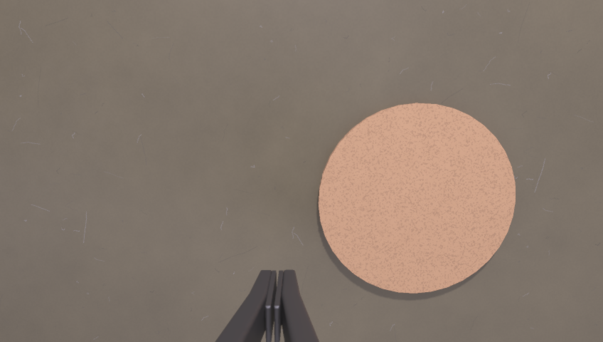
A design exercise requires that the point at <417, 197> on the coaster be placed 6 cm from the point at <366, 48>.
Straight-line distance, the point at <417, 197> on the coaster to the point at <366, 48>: 7 cm.
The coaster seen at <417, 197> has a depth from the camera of 18 cm.
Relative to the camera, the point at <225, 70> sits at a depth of 18 cm.
